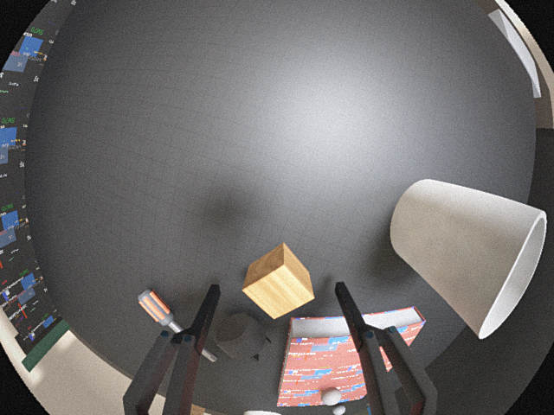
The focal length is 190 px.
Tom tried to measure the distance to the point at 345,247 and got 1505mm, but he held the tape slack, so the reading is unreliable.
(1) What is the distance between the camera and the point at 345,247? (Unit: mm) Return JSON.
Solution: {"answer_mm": 140}
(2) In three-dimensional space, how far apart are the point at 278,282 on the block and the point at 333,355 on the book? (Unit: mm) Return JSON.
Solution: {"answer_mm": 116}
